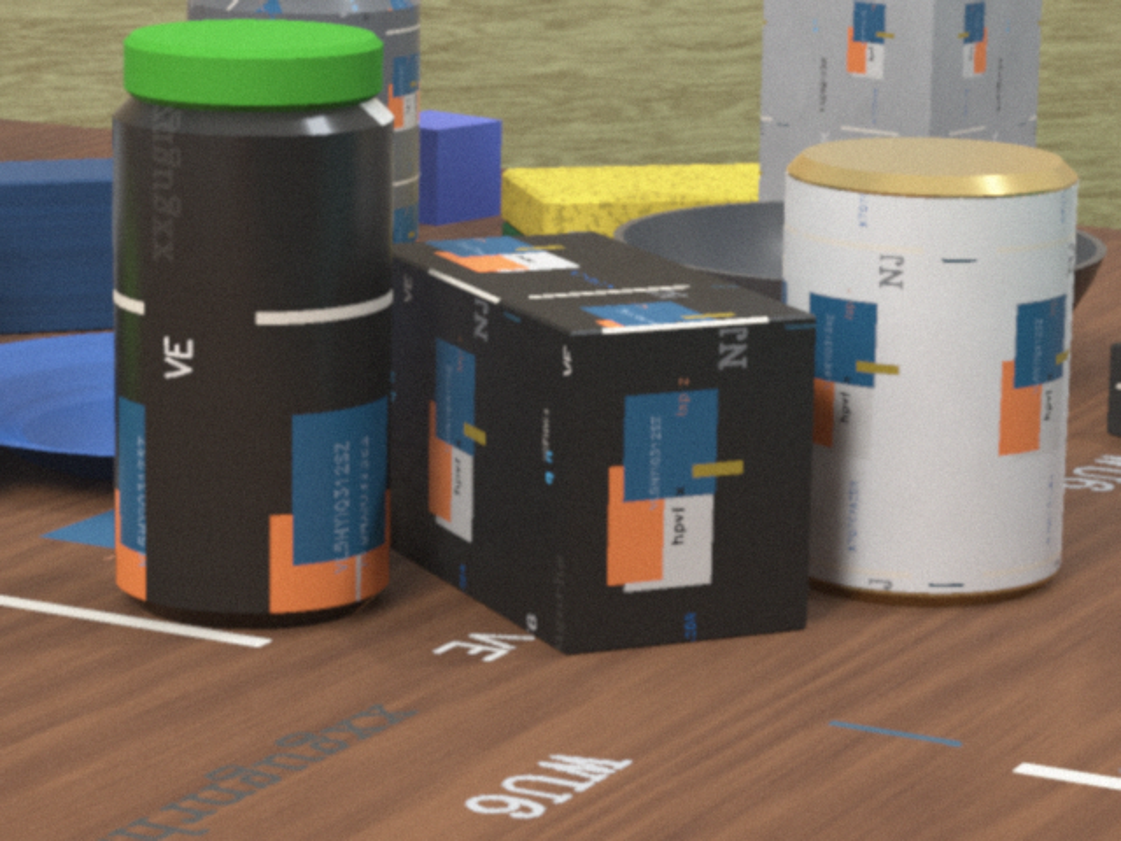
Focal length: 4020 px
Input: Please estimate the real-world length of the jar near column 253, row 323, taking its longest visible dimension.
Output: Estimated 15.1cm.
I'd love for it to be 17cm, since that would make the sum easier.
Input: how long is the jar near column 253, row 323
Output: I make the jar near column 253, row 323 about 15.1cm.
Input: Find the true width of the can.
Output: Somewhere near 6.5cm.
